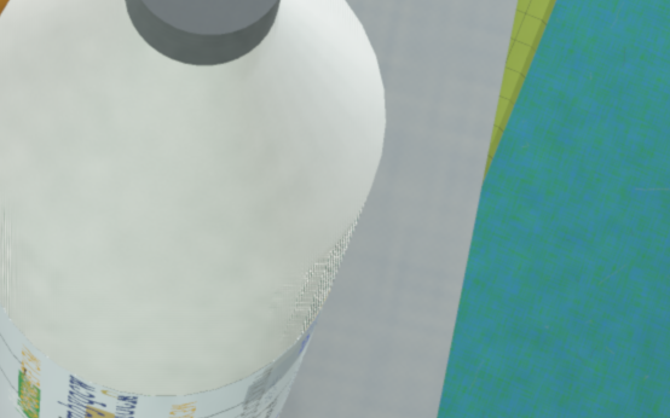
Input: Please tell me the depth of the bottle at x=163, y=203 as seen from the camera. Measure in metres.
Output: 0.549 m.
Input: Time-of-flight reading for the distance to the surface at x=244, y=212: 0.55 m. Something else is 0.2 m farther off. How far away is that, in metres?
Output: 0.75 m.
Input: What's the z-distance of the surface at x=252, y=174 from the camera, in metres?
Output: 0.544 m.
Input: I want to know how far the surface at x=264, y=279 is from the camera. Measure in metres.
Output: 0.566 m.
